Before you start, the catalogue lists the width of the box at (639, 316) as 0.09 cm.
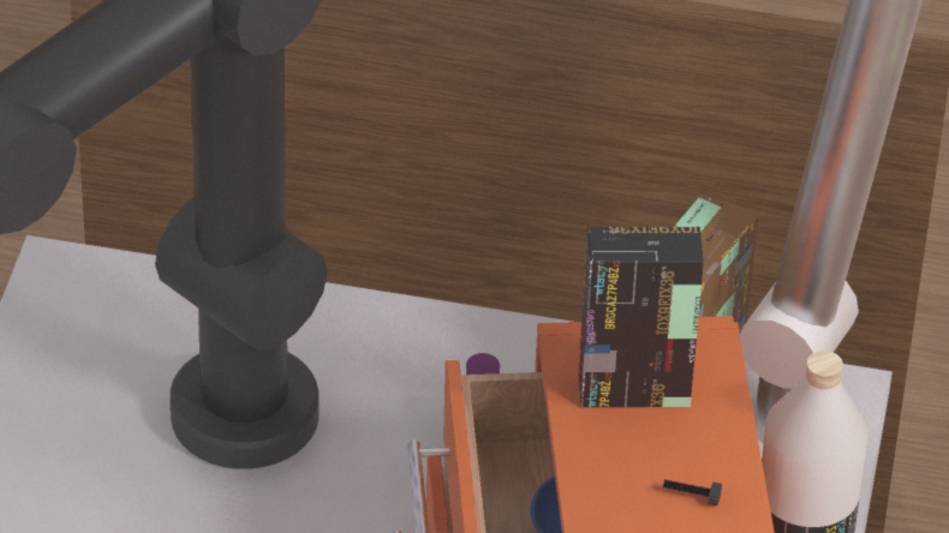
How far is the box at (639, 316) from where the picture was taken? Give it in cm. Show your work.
0.09 cm can't be right, so I'll go by the picture.
True size ≈ 9.5 cm
Endpoints: (583, 313), (697, 320)
Size in pixels = √((697 - 583)² + (320 - 313)²) = 114 px
Focal length ≈ 4090 px
Depth = focal length × true size / size in pixels = 4090 × 9.5 / 114 = 340.8 cm
